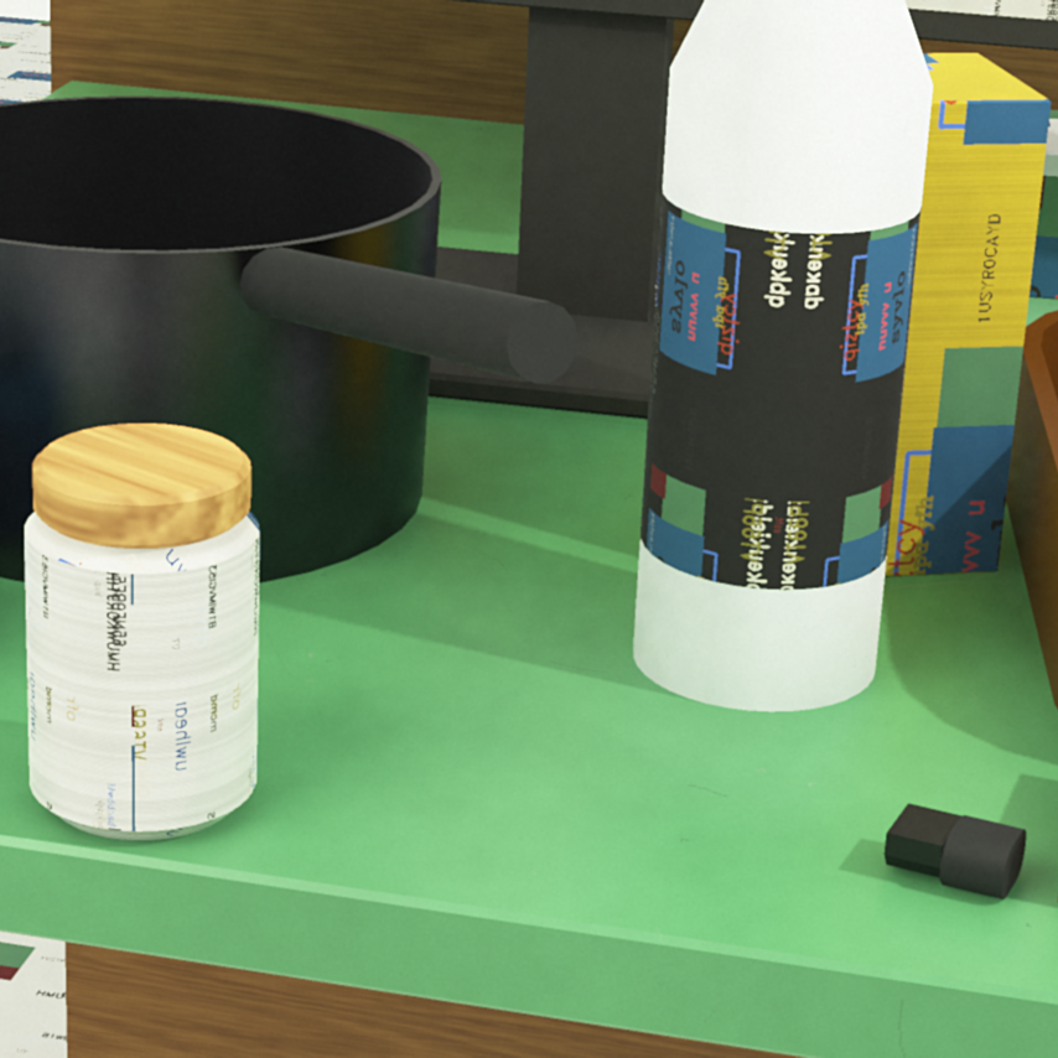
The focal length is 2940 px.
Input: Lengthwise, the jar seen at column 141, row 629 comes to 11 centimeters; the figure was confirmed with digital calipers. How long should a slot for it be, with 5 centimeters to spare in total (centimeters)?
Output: That would be 16 centimeters.
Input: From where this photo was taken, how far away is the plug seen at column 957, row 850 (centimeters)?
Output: 76.7 centimeters.
